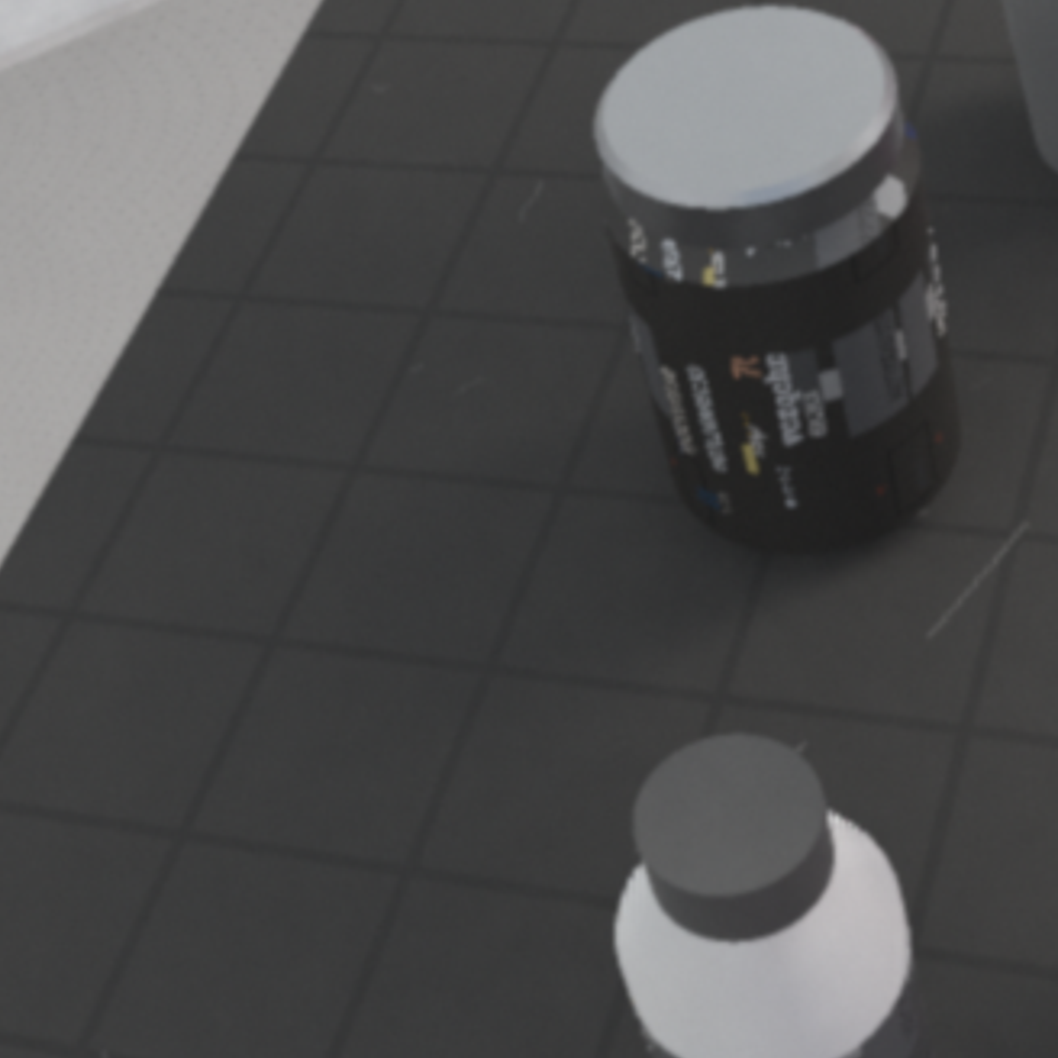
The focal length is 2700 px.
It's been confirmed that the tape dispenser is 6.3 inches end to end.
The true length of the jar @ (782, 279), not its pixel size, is 4.5 inches.
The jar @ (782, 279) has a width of 2.4 inches.
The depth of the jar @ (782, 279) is 20.3 inches.
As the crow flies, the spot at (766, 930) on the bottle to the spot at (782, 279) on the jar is 5.7 inches.
